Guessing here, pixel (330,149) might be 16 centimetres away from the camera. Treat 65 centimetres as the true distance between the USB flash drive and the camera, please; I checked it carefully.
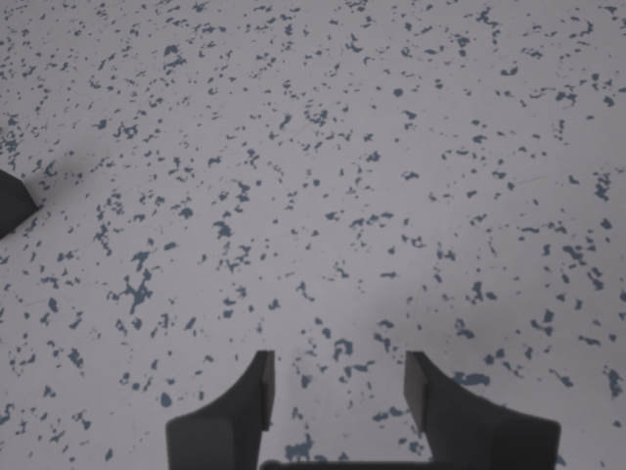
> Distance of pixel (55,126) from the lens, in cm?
roughly 23.9 cm
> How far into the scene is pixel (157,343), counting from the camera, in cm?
roughly 16.8 cm
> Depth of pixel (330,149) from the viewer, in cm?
roughly 19.3 cm
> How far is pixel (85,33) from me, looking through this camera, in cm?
roughly 27.5 cm
